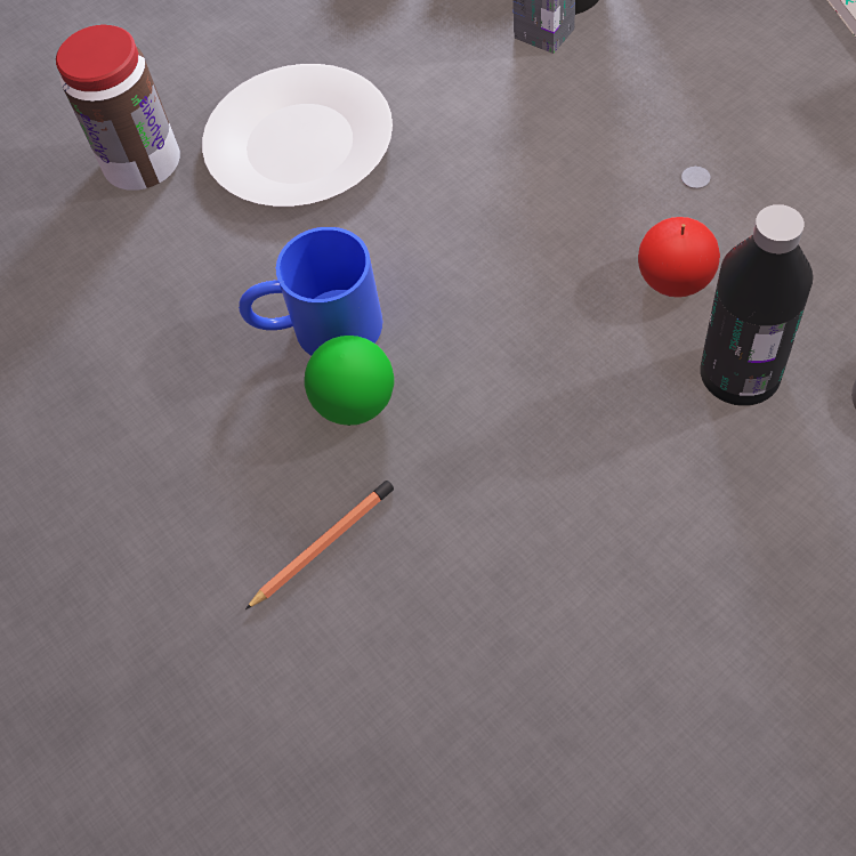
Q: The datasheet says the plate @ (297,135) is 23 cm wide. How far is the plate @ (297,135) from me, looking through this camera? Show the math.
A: Physical size ≈ 23.0 cm (given)
Edges: (204, 158), (389, 111)
Size in the image = √((389 - 204)² + (158 - 111)²) = 191 px
Focal length ≈ 1170 px
Distance = focal length · physical size / size in the image = 1170 · 23.0 / 191 = 140.9 cm
